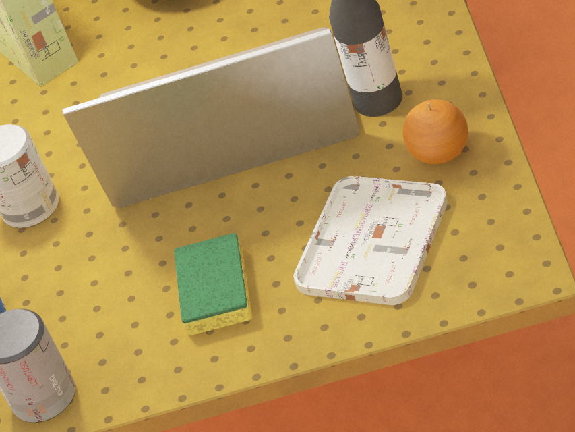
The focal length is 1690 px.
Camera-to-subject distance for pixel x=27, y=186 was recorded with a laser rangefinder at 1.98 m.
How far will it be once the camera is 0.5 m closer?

It works out to 1.48 m.

